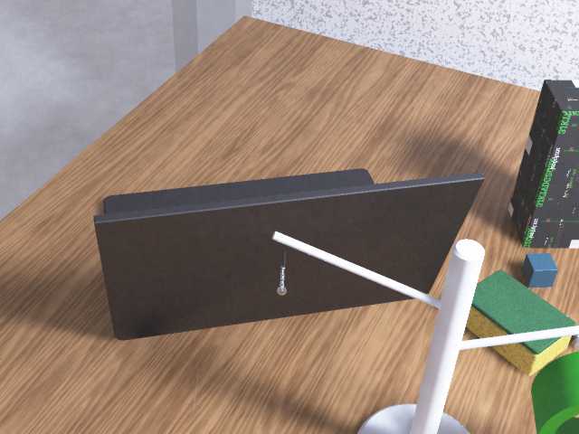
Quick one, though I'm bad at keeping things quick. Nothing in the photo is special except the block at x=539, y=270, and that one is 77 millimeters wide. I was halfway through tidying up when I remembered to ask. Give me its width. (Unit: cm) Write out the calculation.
Physical size ≈ 7.7 cm (your figure)
There's nothing to calculate: the width is 7.7 cm.
